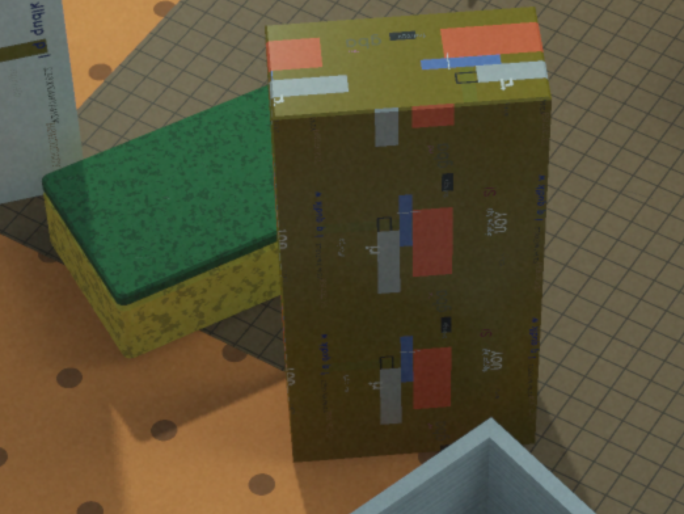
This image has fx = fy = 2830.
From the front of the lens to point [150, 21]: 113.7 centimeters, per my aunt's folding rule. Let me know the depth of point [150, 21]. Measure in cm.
113.7 centimetres
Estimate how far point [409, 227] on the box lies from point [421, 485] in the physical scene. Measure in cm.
about 8.8 centimetres
